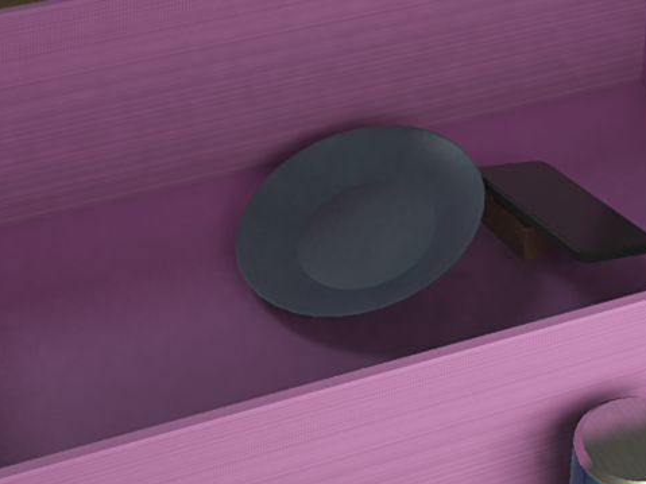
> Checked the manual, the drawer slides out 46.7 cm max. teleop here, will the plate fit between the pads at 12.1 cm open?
Nope.
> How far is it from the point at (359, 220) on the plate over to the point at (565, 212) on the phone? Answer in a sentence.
Going straight from the point at (359, 220) on the plate to the point at (565, 212) on the phone covers 15.1 cm.
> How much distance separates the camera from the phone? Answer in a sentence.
The phone has a depth from the camera of 94.2 cm.
